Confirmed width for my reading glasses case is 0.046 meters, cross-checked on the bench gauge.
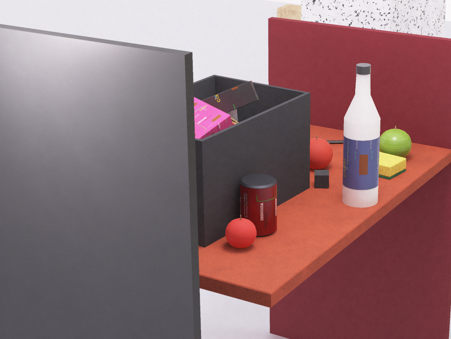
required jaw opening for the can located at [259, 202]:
0.07 meters
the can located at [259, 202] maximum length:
0.13 meters
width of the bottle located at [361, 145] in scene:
0.07 meters
